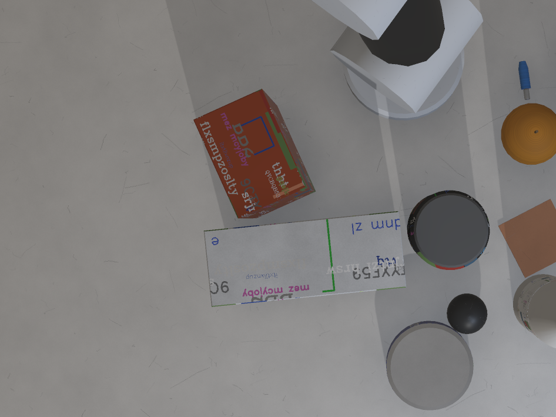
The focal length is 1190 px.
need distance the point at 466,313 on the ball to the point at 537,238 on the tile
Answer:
10.9 centimetres
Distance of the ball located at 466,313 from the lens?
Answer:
115.3 centimetres
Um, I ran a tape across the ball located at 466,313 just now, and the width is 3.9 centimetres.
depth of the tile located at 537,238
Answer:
119.7 centimetres
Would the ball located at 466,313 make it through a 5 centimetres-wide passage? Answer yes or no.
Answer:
yes
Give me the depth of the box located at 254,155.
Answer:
103.7 centimetres
